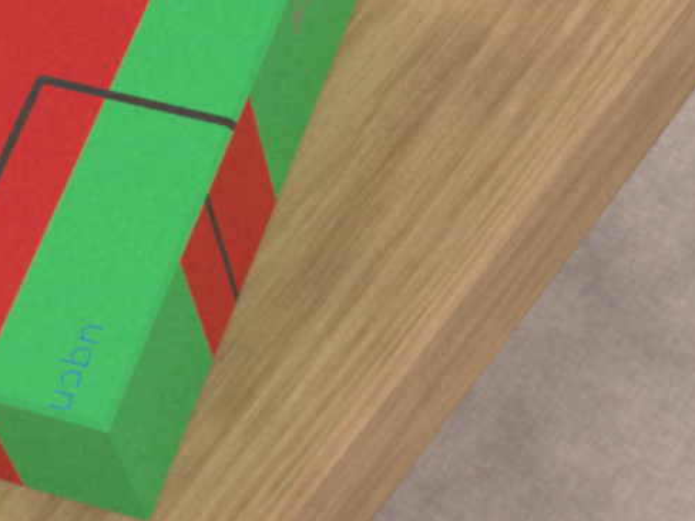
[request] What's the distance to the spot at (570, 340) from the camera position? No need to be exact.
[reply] ~133 cm.
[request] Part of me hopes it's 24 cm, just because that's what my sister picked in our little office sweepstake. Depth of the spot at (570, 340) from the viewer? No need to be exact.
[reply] ~133 cm.
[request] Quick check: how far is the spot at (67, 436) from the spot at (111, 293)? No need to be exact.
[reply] ~2 cm.
